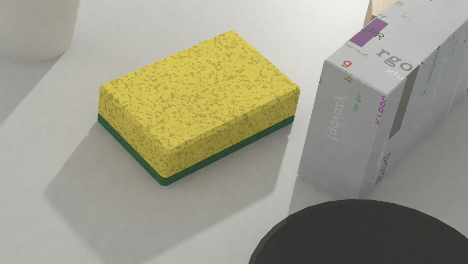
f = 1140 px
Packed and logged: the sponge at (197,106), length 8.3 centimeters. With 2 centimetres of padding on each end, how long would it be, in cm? It works out to 12.3 centimetres.
